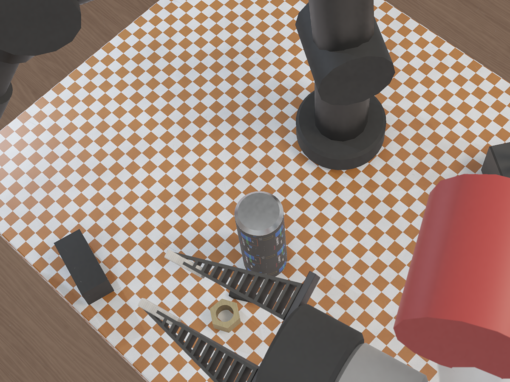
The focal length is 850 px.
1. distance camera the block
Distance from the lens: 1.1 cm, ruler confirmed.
I think there's been a mix-up: it looks like 100.5 cm, not 1.1 cm.
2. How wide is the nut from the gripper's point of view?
about 3.1 cm
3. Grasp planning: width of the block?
about 3.5 cm
